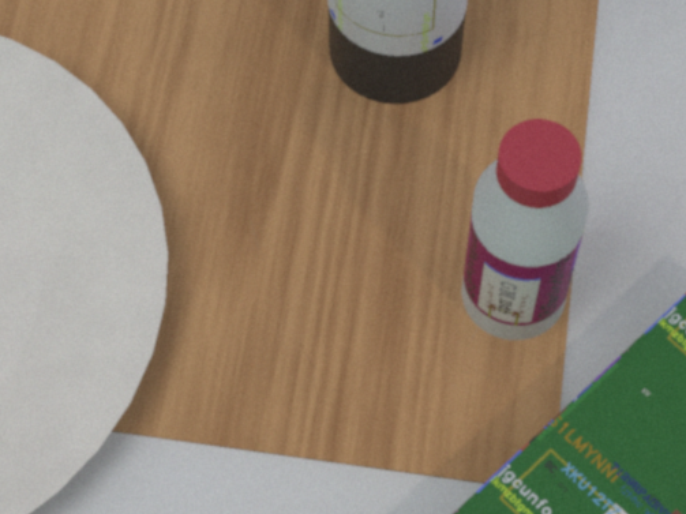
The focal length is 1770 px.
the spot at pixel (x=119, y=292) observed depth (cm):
72.4
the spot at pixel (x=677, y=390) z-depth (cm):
68.6
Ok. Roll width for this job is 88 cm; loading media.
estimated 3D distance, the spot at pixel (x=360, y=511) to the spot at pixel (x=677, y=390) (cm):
13.2
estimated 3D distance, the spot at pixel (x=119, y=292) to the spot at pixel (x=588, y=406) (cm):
19.5
